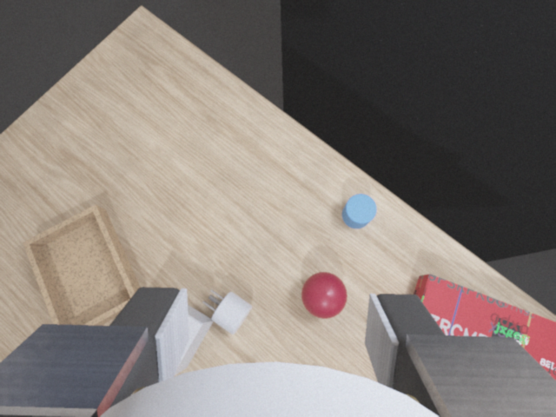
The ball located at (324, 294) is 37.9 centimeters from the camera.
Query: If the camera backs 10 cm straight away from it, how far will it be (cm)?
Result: 47.9 cm
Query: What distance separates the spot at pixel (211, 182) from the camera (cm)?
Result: approximately 46.6 cm
